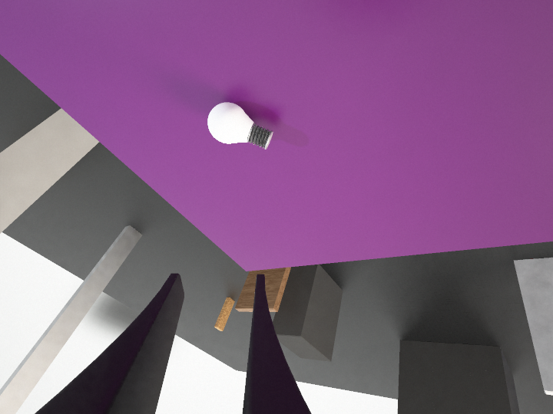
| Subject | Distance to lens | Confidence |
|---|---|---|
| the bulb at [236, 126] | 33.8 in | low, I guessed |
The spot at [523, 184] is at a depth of 9.1 in.
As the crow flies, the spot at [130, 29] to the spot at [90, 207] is 99.9 in.
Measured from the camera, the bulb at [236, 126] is 9.3 in away.
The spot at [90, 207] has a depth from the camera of 93.4 in.
